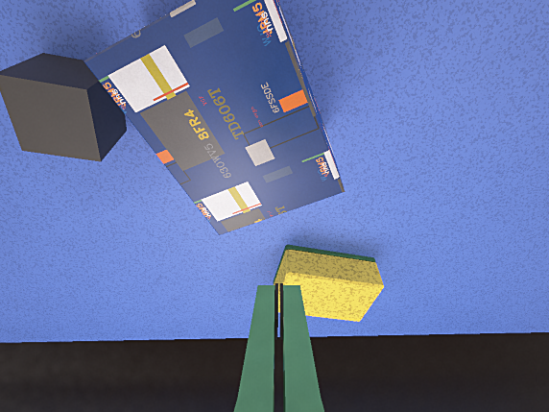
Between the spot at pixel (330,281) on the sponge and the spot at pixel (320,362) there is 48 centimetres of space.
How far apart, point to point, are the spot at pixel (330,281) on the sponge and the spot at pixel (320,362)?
48 centimetres

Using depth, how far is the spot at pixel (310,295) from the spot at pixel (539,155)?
~31.6 centimetres

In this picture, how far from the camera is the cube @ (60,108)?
~25.2 centimetres

